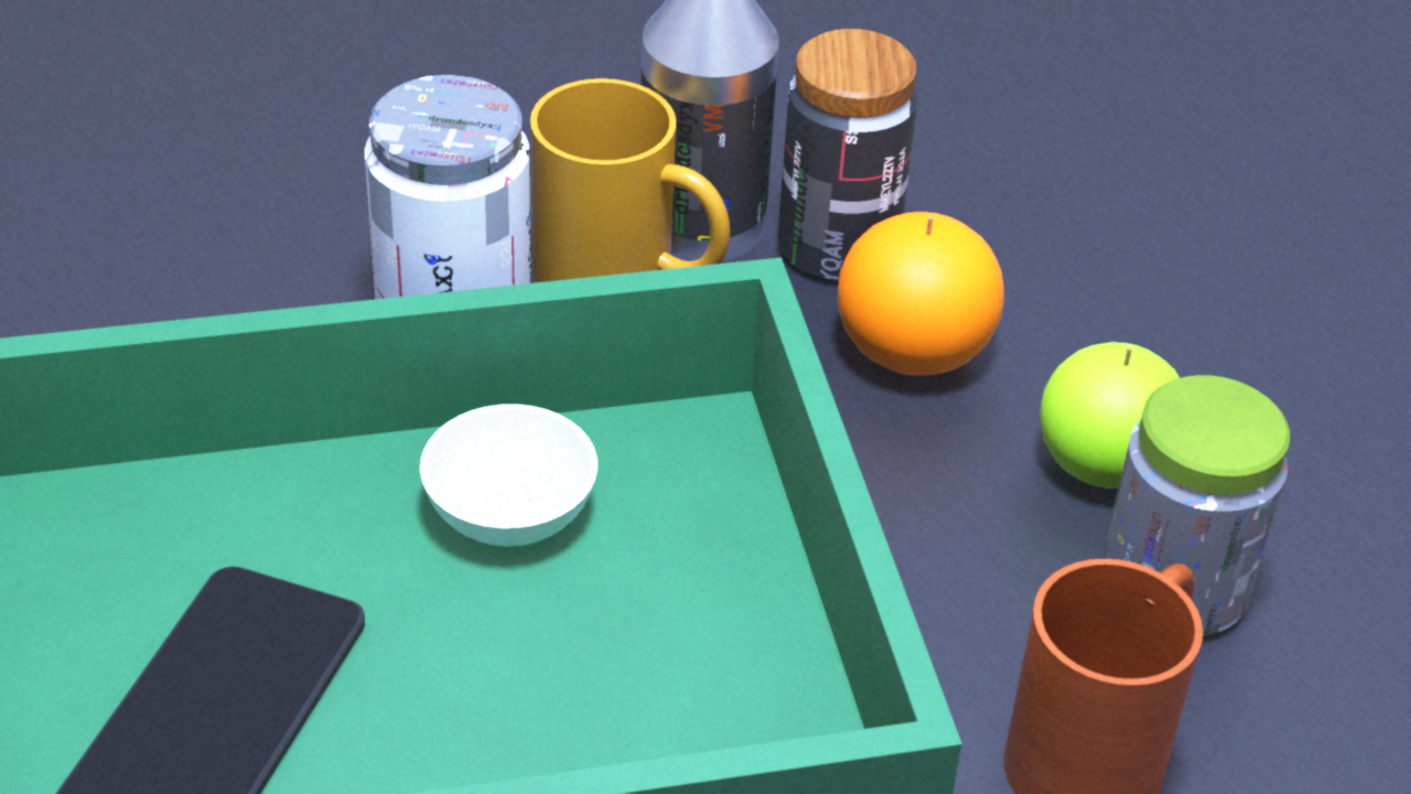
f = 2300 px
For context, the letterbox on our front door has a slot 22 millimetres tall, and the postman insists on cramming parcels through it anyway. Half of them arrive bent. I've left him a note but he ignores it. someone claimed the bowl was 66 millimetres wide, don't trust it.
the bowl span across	79 millimetres.
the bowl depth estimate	1080 millimetres.
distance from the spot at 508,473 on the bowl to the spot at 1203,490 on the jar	322 millimetres.
